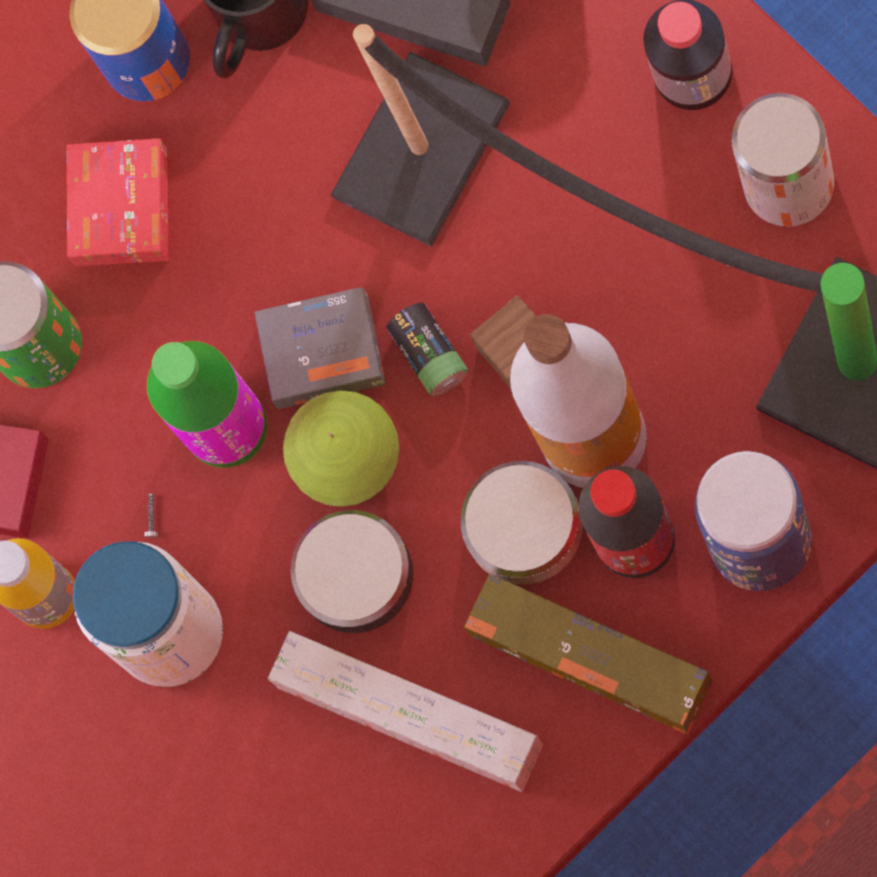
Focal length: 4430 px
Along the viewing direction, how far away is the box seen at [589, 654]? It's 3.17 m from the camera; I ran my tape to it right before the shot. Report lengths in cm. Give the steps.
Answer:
Distance from the camera ≈ 317.0 cm (given)
Answer: 317.0 cm
